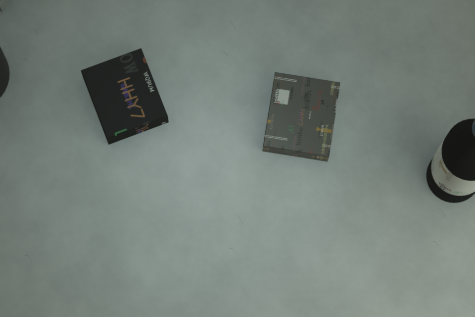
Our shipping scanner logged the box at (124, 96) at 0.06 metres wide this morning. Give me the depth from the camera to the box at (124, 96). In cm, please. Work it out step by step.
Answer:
True size ≈ 6.0 cm (your figure)
Opposite edges: (94, 107), (155, 84)
Size in pixels = sqrt((155 - 94)^2 + (107 - 84)^2) = 65 px
Focal length ≈ 1490 px
Depth = focal length * true size / size in pixels = 1490 * 6.0 / 65 = 137.5 cm
